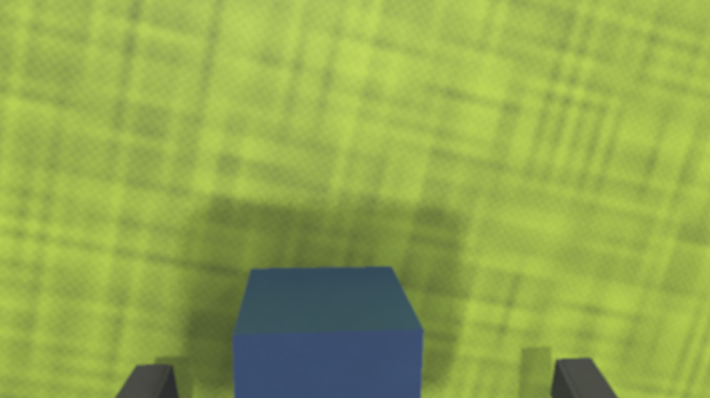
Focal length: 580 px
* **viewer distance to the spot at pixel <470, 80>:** 5 in
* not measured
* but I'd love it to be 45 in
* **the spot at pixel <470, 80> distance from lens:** 5 in
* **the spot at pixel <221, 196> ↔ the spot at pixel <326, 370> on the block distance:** 2 in
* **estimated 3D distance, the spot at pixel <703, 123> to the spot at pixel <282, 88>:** 4 in
